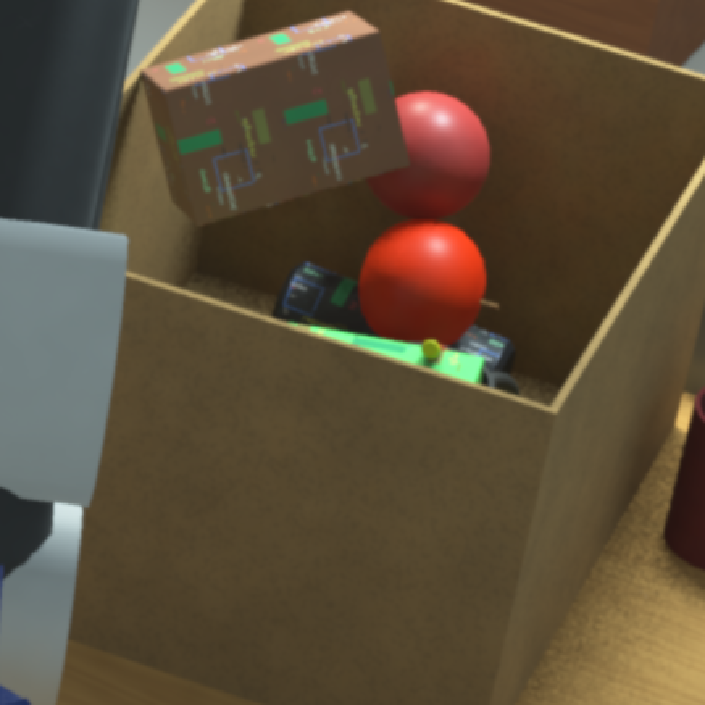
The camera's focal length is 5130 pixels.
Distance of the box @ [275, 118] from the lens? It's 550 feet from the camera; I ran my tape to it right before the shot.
550 feet can't be right. It looks like about 8.9 feet.
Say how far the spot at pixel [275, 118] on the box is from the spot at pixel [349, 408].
0.7 feet.
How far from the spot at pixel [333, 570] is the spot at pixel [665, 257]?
0.9 feet.
